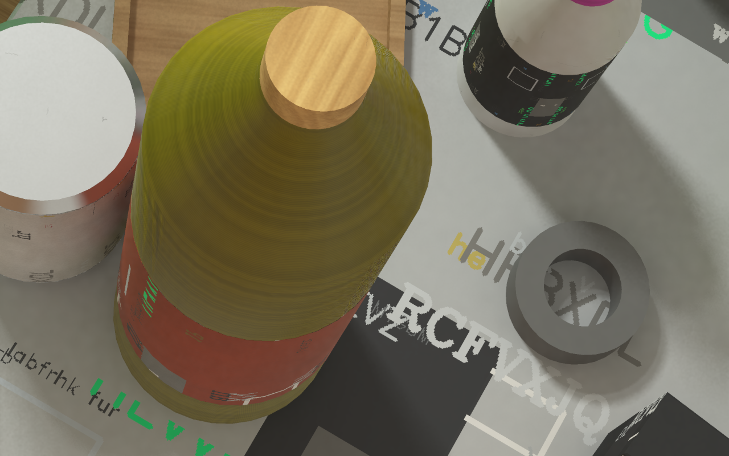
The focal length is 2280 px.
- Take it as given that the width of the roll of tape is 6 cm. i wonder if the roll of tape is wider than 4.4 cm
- yes
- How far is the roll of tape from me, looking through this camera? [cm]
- 94.6 cm
